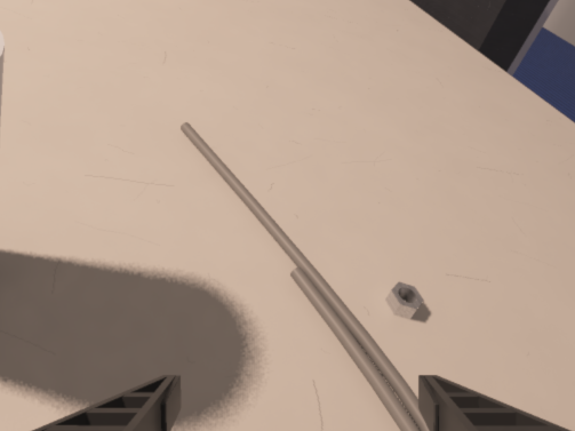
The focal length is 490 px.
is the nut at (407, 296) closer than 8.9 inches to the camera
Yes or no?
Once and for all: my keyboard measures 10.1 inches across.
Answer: no
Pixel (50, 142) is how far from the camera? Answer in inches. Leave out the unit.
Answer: 11.1
